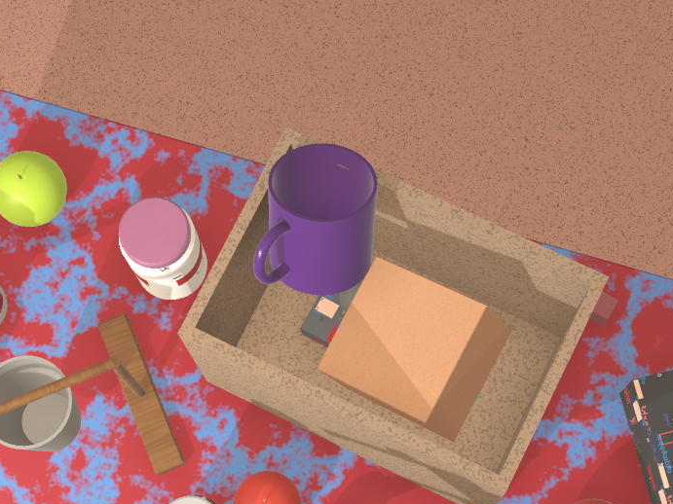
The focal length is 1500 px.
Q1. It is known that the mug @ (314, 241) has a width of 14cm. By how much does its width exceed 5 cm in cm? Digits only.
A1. 9

